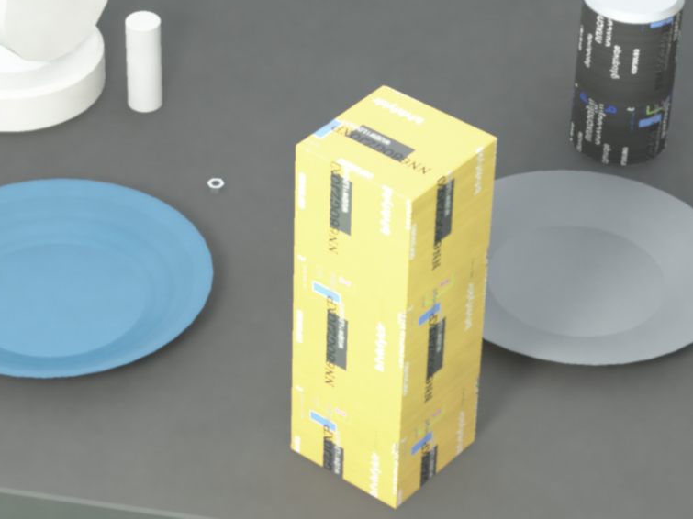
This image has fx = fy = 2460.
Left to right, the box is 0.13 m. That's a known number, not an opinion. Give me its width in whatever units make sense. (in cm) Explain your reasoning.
True size ≈ 13.0 cm (as stated)
There's nothing to calculate: the width is 13.0 cm.
